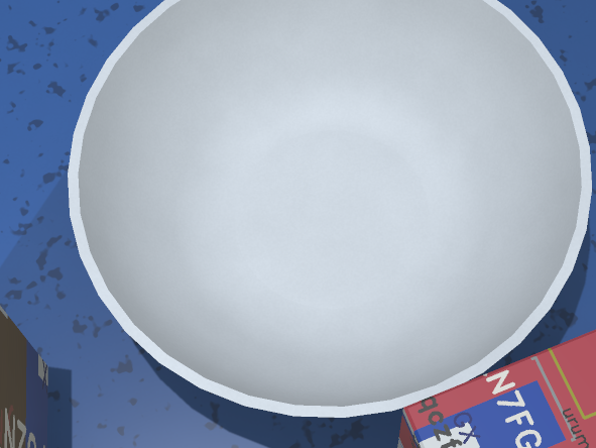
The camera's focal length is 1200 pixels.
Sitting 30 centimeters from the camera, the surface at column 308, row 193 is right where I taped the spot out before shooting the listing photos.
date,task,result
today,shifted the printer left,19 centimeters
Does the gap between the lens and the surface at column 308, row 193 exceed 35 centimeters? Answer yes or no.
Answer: no
